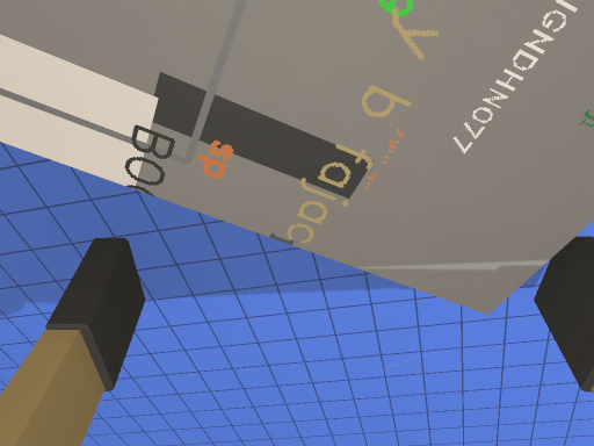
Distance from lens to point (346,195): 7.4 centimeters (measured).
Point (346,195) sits 7.4 centimeters from the camera.
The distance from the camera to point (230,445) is 15.5 centimeters.
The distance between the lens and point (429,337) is 11.4 centimeters.
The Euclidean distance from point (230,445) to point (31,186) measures 10.7 centimeters.
